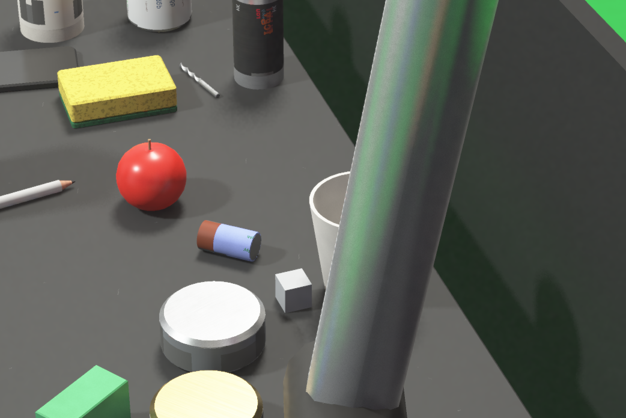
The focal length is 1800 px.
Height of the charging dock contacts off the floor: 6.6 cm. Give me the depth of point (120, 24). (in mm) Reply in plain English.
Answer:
Looks like 1905 mm.
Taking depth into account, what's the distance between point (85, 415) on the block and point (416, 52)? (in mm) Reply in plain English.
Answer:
429 mm
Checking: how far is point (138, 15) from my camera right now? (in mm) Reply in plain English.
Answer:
It's 1880 mm away.
